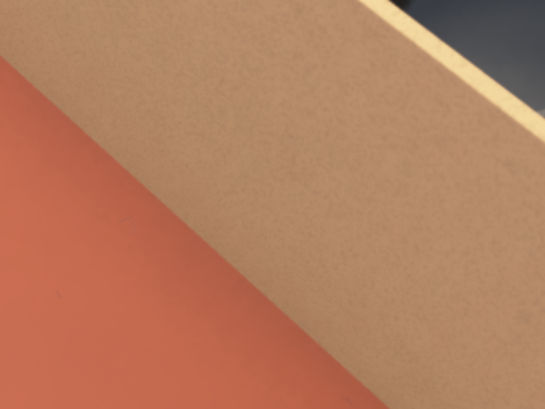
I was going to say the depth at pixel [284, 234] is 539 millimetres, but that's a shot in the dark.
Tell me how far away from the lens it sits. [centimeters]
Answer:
47 centimetres.
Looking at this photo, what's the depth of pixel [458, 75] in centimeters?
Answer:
31.2 centimetres.
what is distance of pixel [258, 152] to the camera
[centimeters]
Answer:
43.9 centimetres.
